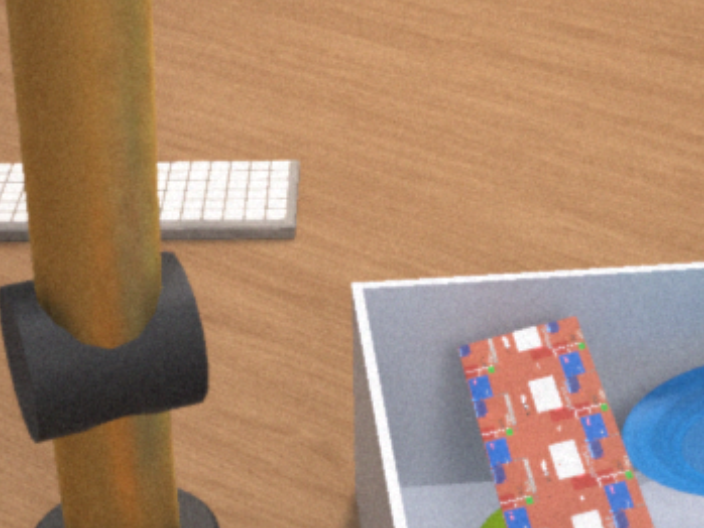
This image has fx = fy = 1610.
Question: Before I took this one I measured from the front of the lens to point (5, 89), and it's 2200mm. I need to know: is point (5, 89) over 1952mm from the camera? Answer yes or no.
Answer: yes

